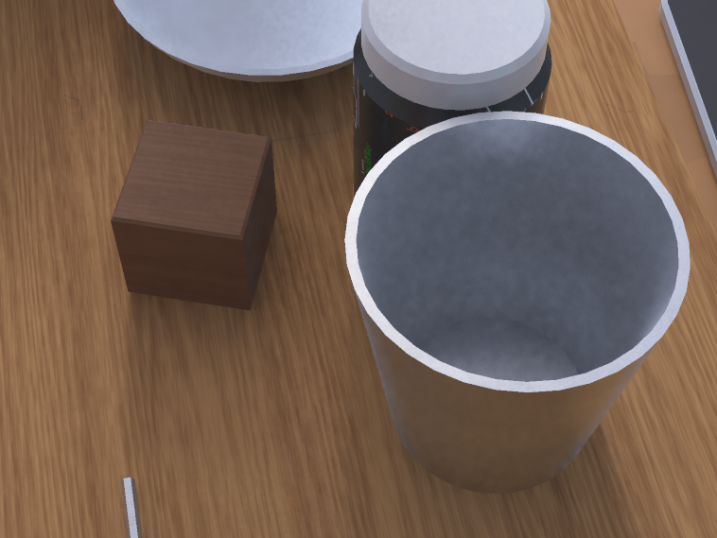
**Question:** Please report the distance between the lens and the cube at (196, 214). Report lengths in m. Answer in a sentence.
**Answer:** The distance from the camera to the cube at (196, 214) is 0.428 m.

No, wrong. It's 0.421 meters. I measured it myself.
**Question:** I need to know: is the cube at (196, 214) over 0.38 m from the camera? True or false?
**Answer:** true

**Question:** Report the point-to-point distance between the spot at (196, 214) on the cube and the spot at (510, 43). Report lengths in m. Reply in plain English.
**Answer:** Straight-line distance, the spot at (196, 214) on the cube to the spot at (510, 43): 0.109 m.

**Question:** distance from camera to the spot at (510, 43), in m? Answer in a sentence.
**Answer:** The spot at (510, 43) has a depth from the camera of 0.385 m.

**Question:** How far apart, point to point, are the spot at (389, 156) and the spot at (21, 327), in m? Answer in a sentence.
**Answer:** The straight-line distance between the spot at (389, 156) and the spot at (21, 327) is 0.146 m.

